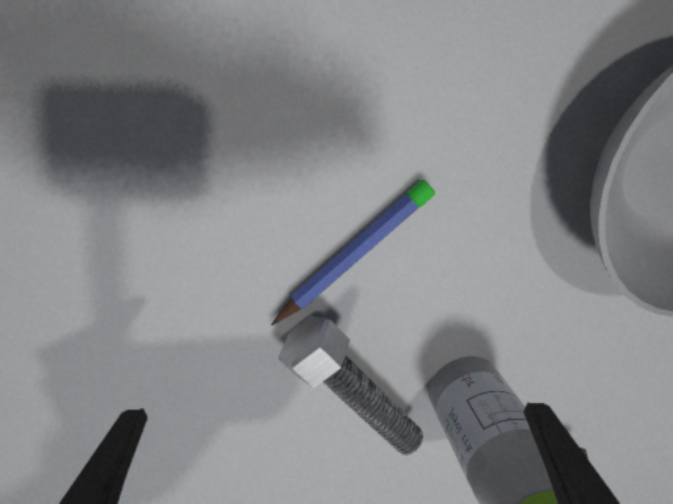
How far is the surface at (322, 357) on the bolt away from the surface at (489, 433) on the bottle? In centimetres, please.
9

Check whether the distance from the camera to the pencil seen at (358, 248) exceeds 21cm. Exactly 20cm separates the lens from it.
no

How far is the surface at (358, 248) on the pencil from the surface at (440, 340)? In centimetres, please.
8

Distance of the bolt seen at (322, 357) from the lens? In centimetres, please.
20

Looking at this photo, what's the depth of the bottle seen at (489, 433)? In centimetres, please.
20

